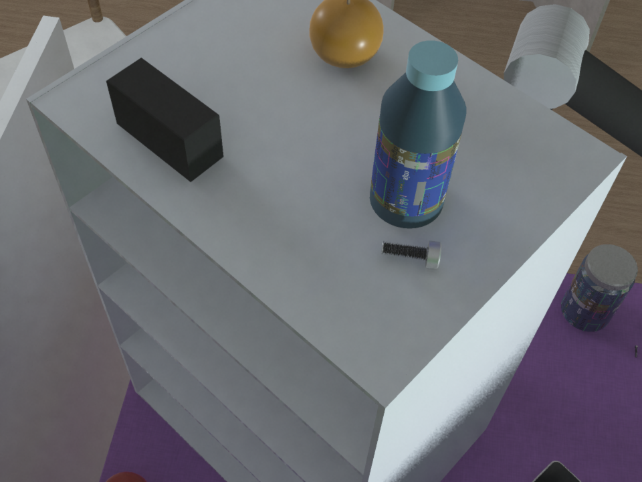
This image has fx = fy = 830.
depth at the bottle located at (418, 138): 20.4 inches
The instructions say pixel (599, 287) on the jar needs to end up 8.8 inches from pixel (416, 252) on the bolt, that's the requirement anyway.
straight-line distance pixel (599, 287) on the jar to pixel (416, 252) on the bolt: 24.2 inches
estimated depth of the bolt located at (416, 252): 22.6 inches
